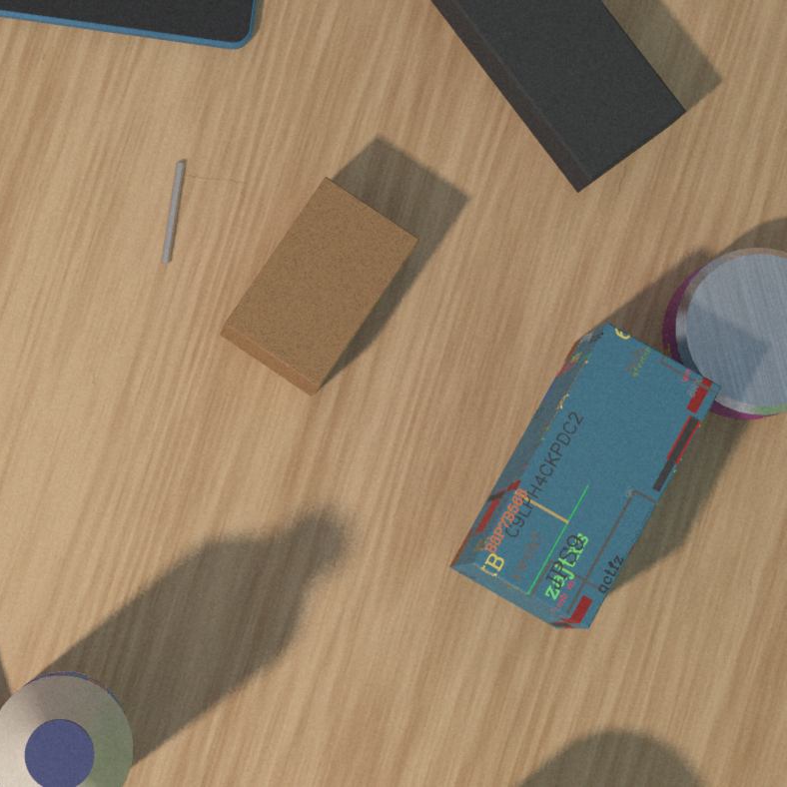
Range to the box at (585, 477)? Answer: 104.7 cm
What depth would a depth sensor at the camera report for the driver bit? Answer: 113.1 cm
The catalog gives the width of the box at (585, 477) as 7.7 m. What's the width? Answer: 7.7 m can't be right. It looks like about 7.7 cm.
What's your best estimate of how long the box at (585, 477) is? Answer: 14.1 cm
